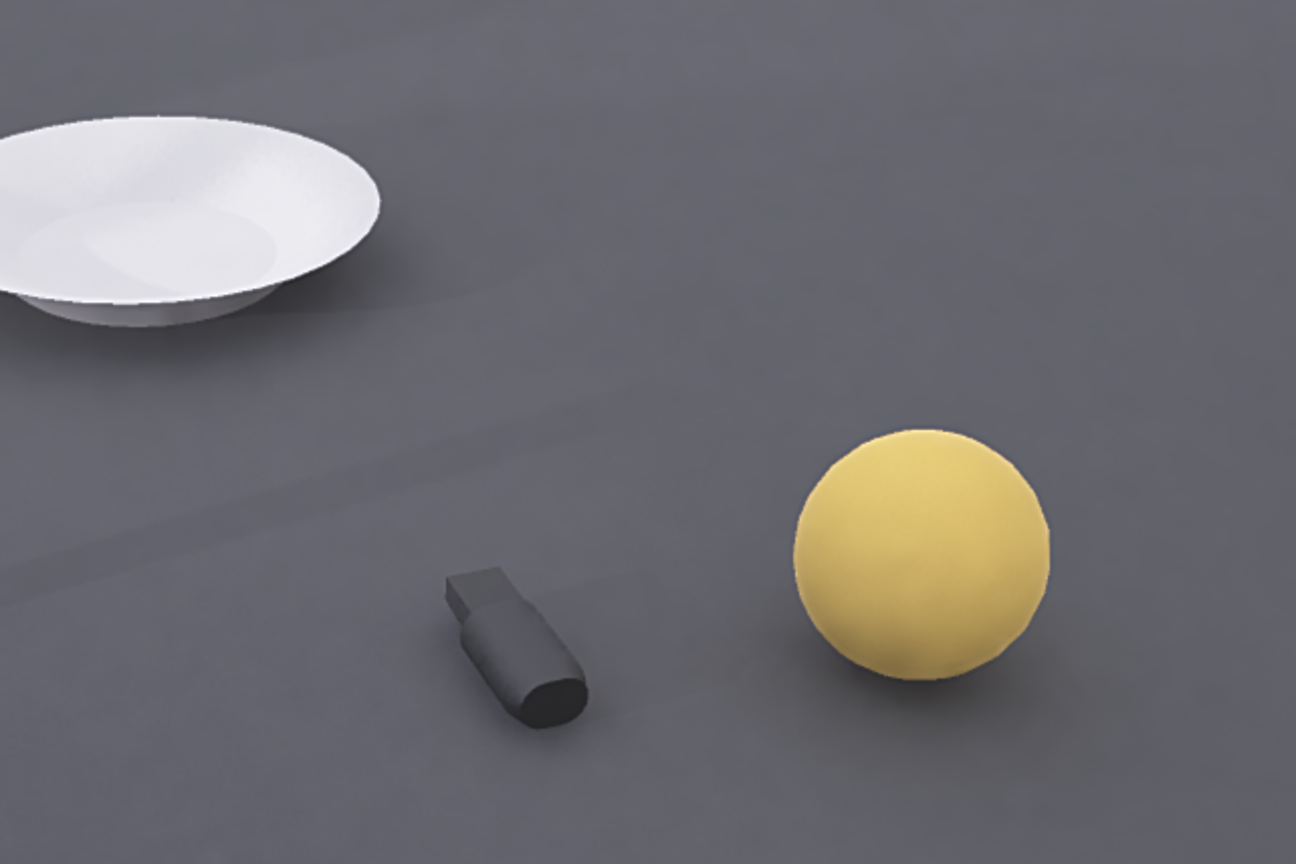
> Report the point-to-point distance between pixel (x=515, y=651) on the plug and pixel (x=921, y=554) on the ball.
3.4 inches
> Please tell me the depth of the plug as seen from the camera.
17.9 inches
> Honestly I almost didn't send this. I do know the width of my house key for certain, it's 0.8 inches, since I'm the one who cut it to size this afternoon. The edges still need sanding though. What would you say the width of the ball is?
2.1 inches
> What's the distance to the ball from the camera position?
17.2 inches
